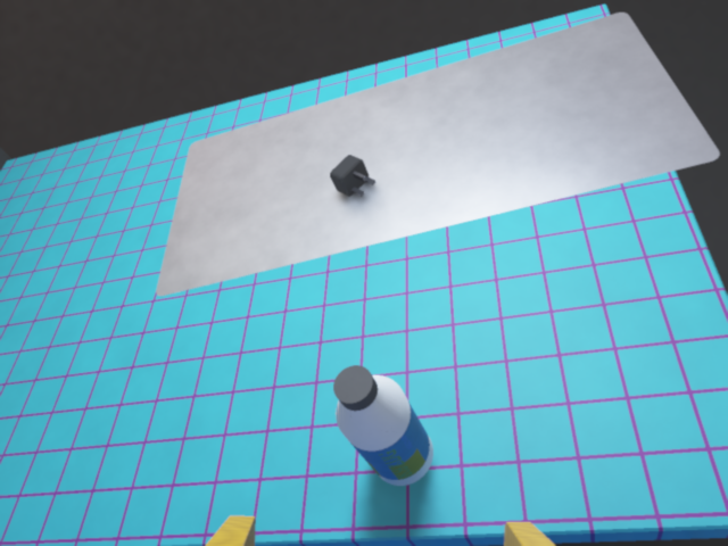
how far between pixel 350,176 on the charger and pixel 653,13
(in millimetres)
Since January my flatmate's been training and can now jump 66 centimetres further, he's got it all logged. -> about 1758 mm
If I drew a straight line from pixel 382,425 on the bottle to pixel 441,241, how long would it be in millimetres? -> about 282 mm
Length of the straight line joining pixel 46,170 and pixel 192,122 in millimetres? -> about 295 mm
